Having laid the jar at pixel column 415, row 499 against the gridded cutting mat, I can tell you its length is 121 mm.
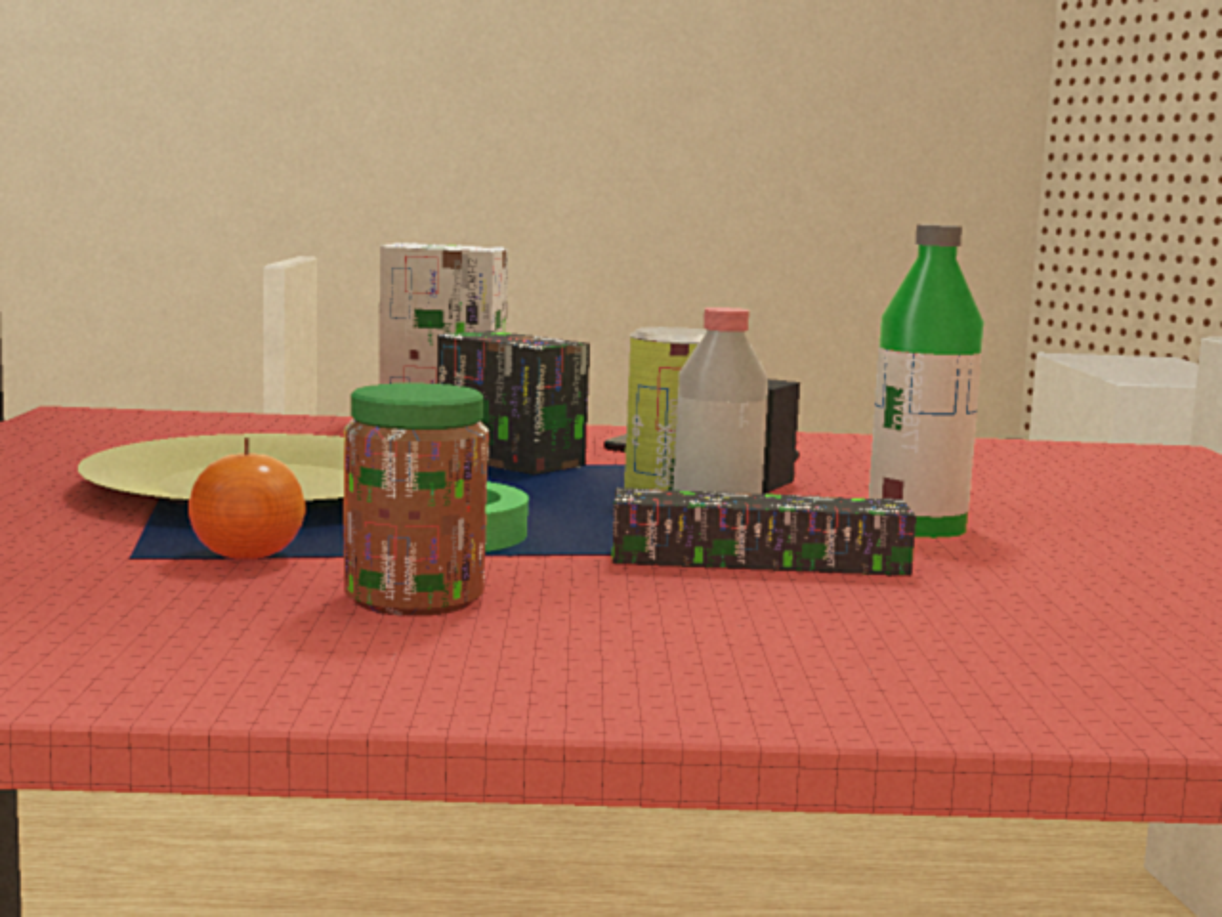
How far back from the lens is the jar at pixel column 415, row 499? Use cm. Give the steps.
Physical size ~ 12.1 cm (as stated)
Opposite edges: (416, 384), (416, 616)
Apparent size = 616 - 384 = 232 px
Focal length ~ 1510 px
Distance = focal length * physical size / apparent size = 1510 * 12.1 / 232 = 78.8 cm
